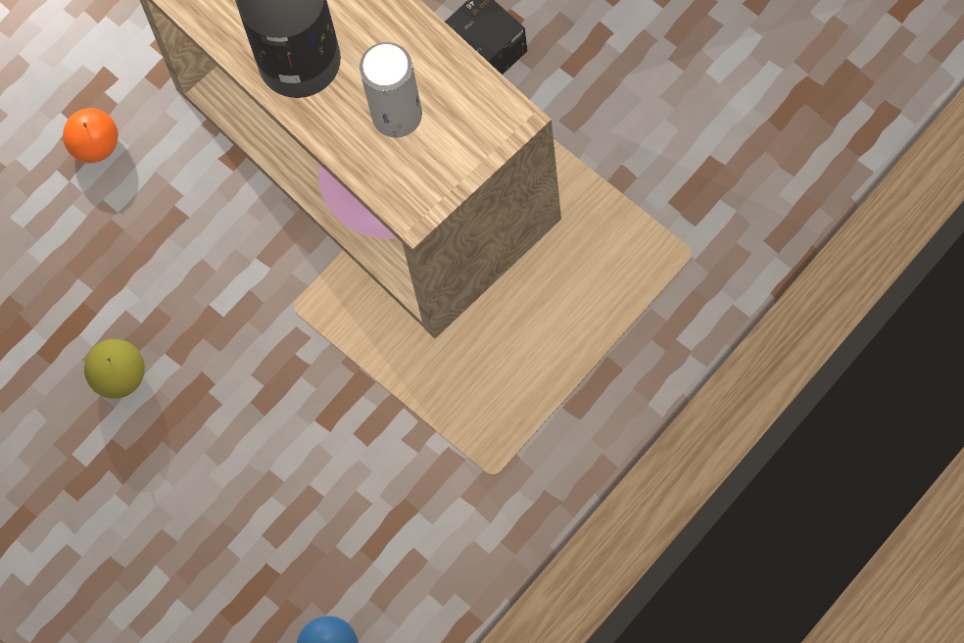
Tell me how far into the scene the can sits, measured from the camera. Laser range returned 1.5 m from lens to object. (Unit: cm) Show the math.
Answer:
Distance from the camera ≈ 150.0 cm (given)
So the depth is 150.0 cm.
